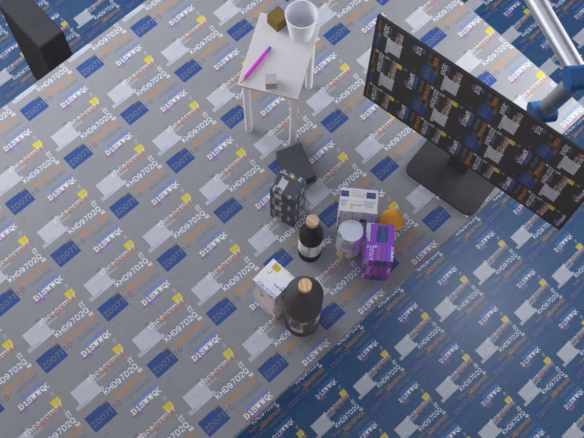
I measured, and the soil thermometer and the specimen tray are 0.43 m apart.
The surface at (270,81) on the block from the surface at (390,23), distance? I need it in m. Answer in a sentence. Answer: In the real scene, the surface at (270,81) on the block and the surface at (390,23) are separated by 0.32 m, point to point.
